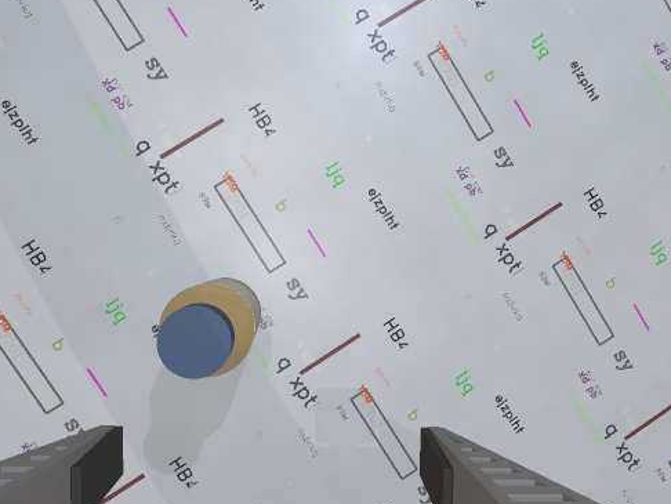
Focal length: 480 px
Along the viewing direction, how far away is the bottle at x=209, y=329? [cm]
19.3 cm
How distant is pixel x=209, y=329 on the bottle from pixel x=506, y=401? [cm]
21.1 cm
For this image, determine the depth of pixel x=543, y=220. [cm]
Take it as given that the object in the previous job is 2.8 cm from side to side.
31.3 cm
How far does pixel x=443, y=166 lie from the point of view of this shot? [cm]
30.7 cm
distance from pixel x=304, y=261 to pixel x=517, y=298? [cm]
14 cm
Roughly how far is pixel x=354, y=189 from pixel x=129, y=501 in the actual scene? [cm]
23.6 cm
